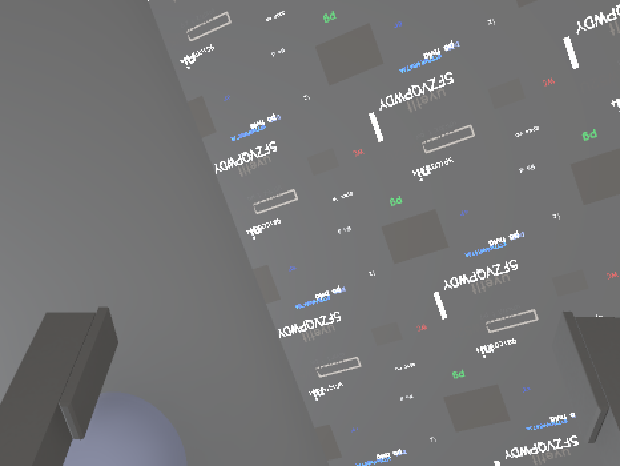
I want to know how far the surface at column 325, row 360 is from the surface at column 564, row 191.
About 8.8 centimetres.

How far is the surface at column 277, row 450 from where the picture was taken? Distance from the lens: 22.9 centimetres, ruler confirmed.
22.9 centimetres.

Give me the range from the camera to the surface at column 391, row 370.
About 20 centimetres.

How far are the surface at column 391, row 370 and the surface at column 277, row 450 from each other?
About 5.7 centimetres.

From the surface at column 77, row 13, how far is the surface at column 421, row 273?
About 13.9 centimetres.

